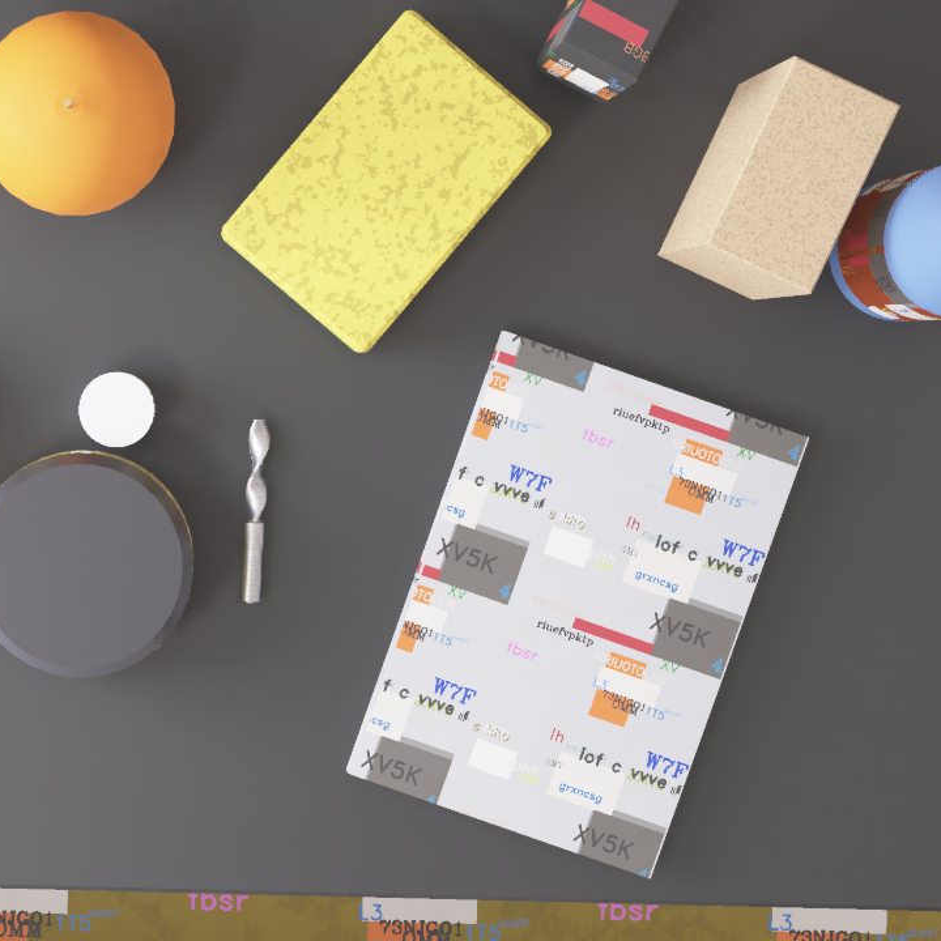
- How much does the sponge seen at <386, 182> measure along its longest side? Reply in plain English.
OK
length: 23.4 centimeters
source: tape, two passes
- Along its longest axis, the sponge seen at <386, 182> measures 23.4 centimeters.
